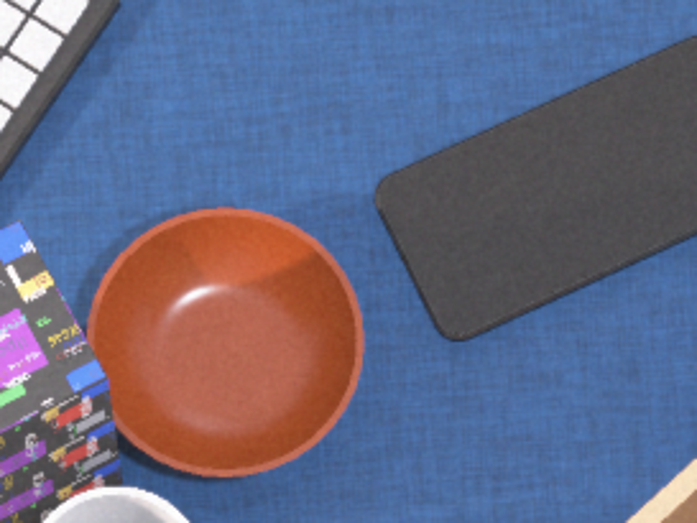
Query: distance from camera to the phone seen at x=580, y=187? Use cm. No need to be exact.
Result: 270 cm
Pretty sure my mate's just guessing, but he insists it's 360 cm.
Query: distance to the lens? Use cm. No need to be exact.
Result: 270 cm
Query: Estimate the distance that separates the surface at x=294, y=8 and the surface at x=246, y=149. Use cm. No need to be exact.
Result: 6 cm
